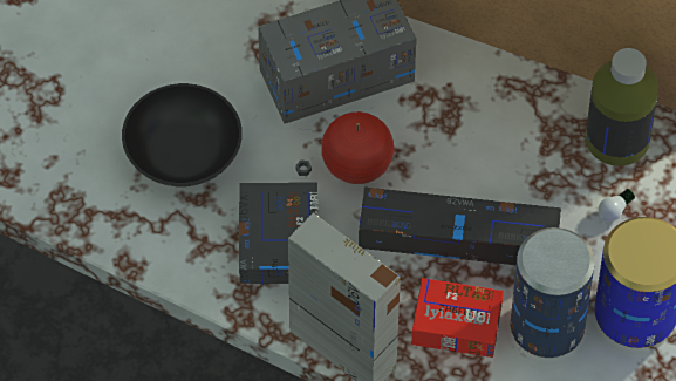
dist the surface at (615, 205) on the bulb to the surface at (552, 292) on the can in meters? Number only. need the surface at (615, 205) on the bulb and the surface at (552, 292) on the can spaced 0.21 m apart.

0.19

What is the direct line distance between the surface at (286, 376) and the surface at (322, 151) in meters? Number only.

0.88

